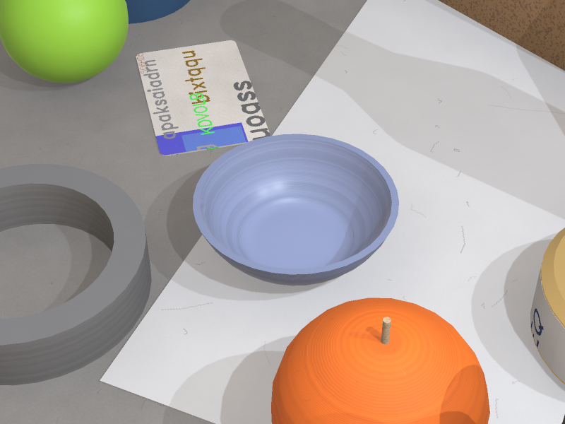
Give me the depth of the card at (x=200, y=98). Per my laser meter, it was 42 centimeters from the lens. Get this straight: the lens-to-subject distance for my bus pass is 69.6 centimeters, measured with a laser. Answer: 42 centimeters
